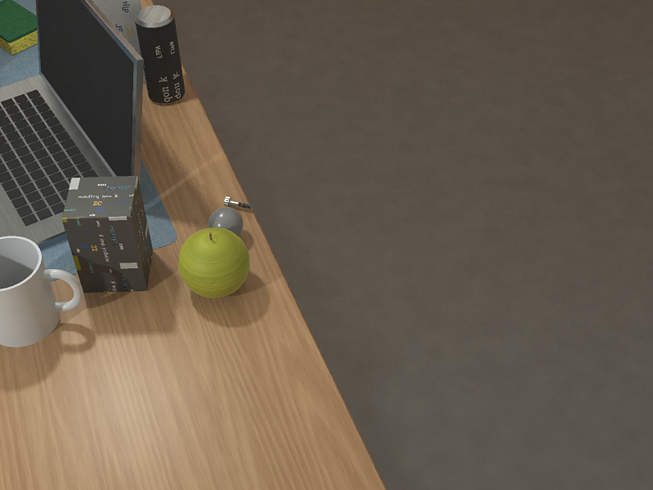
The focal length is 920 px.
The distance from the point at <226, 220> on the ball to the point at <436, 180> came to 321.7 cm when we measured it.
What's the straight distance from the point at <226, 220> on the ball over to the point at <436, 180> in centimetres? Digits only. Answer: 321.7
